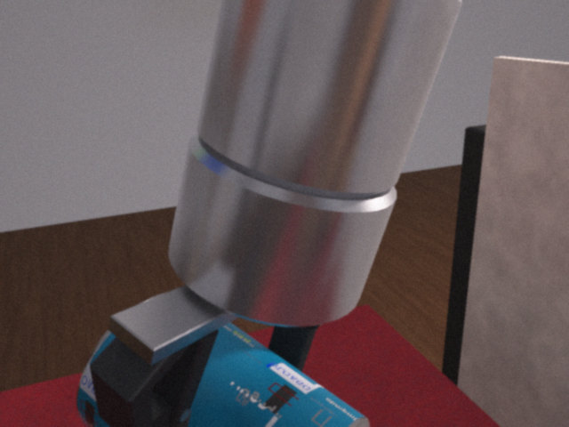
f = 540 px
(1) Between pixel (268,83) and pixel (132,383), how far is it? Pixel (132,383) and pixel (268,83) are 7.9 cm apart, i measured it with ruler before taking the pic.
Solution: 7.9 cm.
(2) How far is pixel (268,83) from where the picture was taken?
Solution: Around 12.3 cm.
